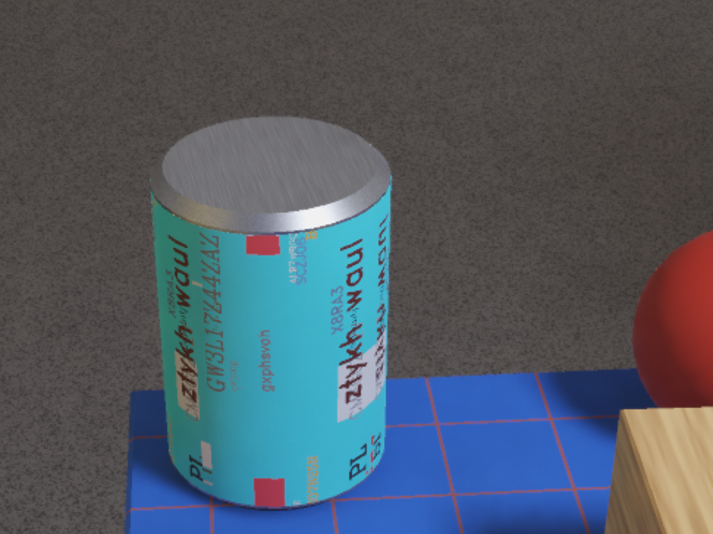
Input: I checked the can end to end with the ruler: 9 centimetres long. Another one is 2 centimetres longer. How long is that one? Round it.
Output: 11 centimetres
